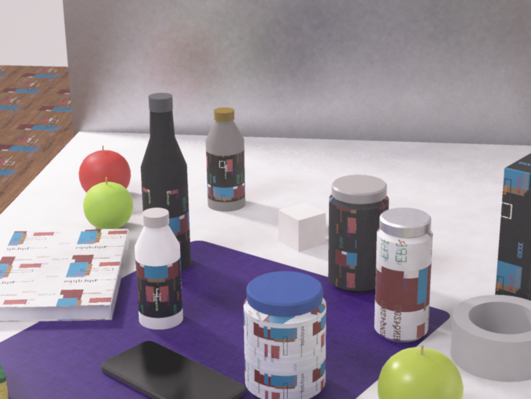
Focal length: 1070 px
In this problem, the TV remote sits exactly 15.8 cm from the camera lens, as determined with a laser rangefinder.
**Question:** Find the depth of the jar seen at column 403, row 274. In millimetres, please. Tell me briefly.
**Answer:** The depth is 1187 mm.

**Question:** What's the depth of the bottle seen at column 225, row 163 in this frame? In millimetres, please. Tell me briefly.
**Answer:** About 1570 mm.

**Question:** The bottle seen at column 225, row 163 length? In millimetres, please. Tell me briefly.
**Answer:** Approximately 153 mm.

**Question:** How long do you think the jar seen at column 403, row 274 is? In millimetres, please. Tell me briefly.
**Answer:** 152 mm.

